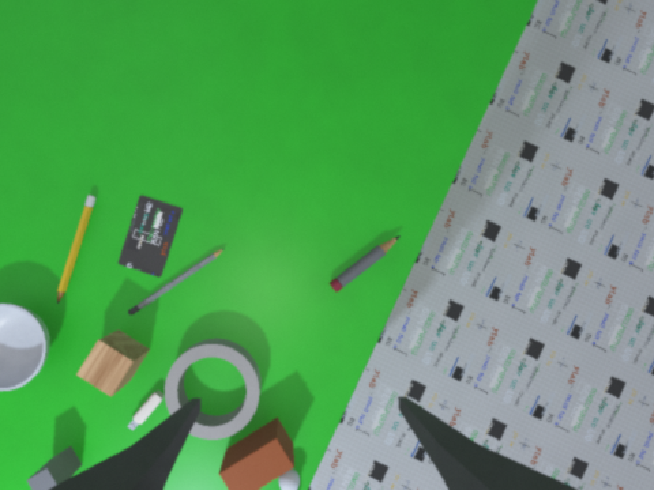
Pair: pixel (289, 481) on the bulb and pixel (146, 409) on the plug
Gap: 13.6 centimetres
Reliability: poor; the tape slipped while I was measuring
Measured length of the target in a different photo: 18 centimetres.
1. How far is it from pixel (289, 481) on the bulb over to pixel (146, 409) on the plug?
~17.8 centimetres.
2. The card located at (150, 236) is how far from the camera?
~36.9 centimetres.
